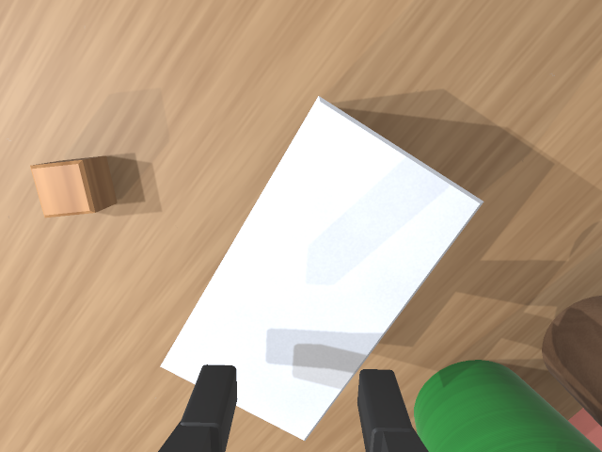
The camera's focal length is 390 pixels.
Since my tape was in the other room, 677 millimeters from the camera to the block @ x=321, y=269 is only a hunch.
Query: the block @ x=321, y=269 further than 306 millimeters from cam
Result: Nope.
